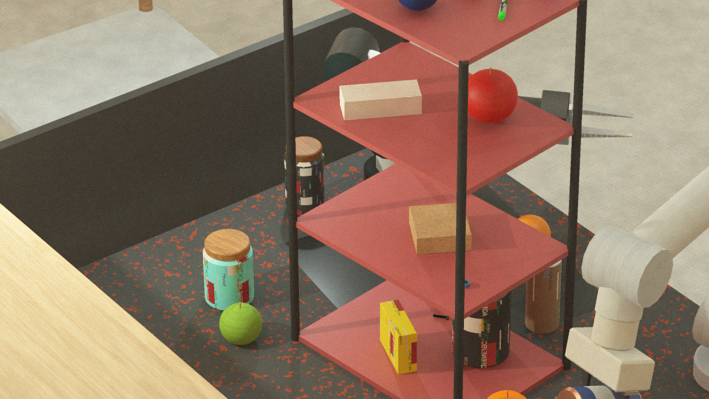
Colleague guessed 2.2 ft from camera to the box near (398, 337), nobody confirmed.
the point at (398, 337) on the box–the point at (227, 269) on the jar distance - 1 ft.
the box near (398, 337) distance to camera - 14 ft.
